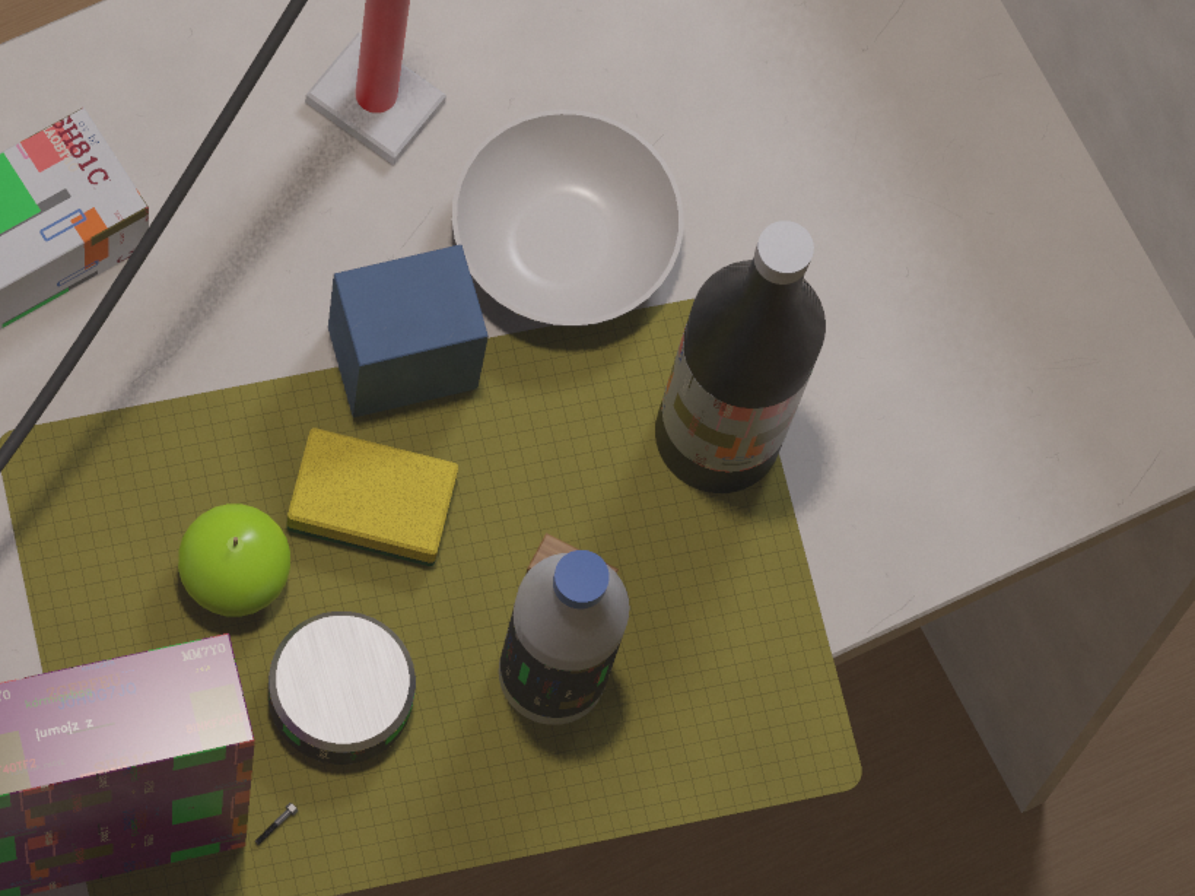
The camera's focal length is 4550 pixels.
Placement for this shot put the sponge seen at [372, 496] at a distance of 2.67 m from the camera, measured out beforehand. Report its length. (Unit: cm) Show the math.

Depth ≈ 267.0 cm (given)
Endpoints: (298, 478), (445, 515)
Size in the image = √((445 − 298)² + (515 − 478)²) = 152 px
Physical size = depth × size in the image ÷ focal length = 267.0 × 152 ÷ 4550 = 8.9 cm
